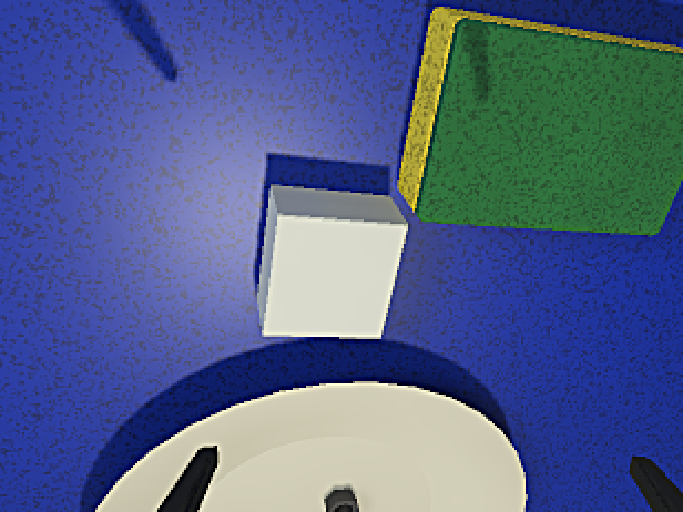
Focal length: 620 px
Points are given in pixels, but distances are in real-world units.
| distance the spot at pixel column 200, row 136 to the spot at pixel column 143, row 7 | 4.5 cm. |
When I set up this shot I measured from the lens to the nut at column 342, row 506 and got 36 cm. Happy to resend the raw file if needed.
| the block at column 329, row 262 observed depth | 25 cm. |
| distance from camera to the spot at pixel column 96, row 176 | 24.8 cm. |
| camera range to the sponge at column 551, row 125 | 23.7 cm. |
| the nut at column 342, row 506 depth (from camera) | 36 cm. |
